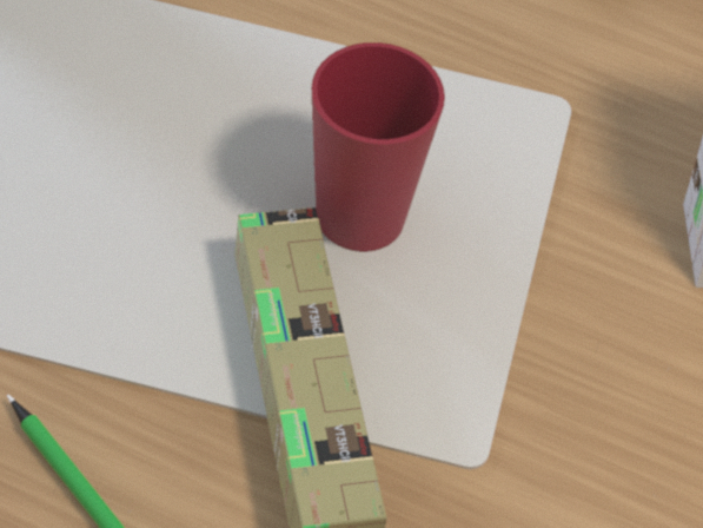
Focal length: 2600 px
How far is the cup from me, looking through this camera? 1.32 m
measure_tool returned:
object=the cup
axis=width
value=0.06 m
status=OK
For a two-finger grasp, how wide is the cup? 0.06 m
